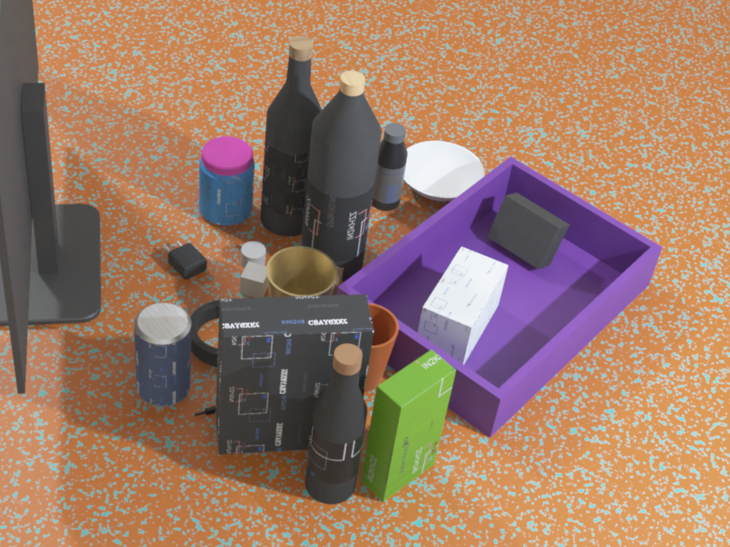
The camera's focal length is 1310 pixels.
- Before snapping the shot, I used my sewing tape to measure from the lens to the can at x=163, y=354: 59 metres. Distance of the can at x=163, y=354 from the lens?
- 59 metres can't be right. It looks like about 1.53 metres.
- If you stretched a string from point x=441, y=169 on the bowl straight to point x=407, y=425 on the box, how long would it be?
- 0.61 metres
